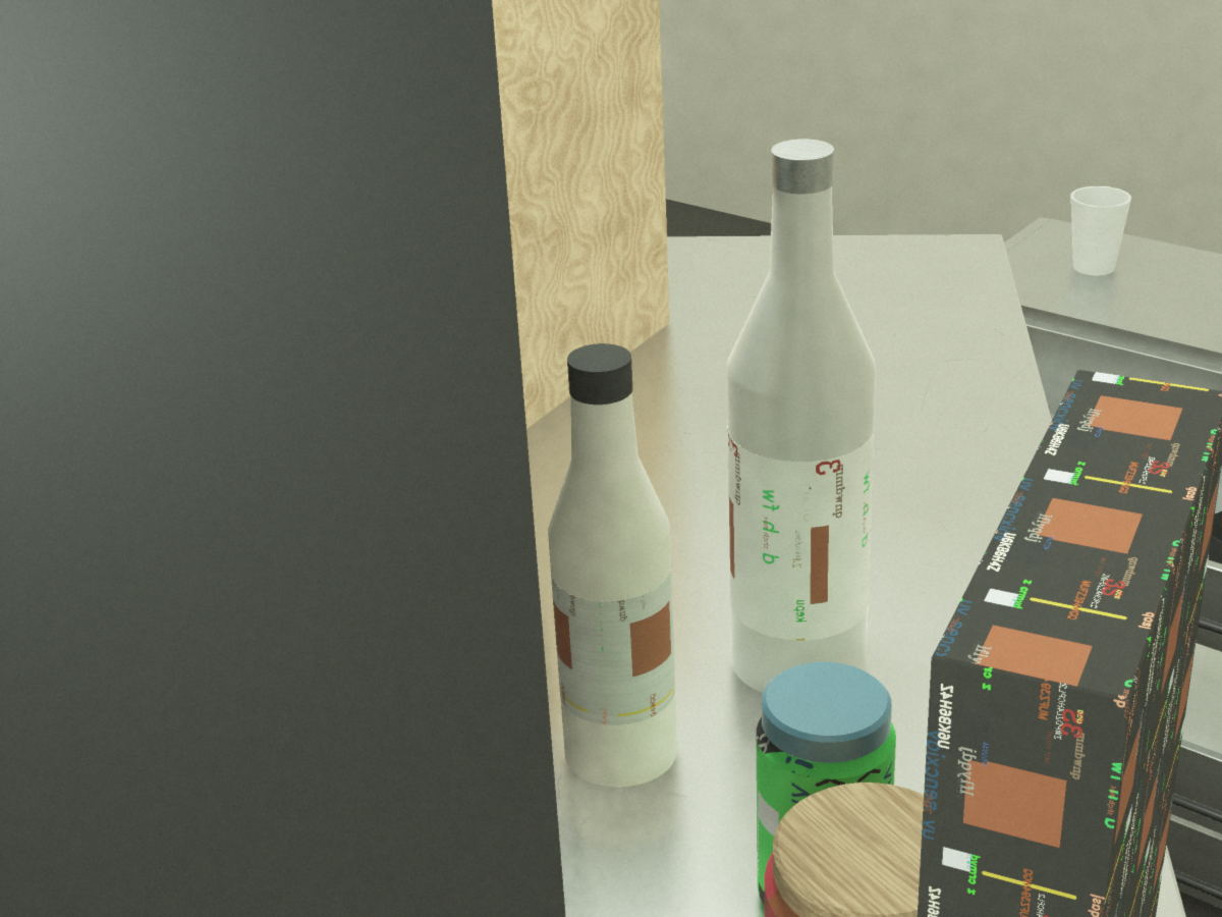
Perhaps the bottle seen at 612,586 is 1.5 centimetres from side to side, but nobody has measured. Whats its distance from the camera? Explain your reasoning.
Real size ~ 5.8 cm
Edges: (551, 567), (670, 562)
Size in pixels = sqrt((670 - 551)**2 + (567 - 562)**2) = 119 px
Focal length ~ 1720 px
Distance from the camera = focal length * real size / size in pixels = 1720 * 5.8 / 119 = 83.8 cm
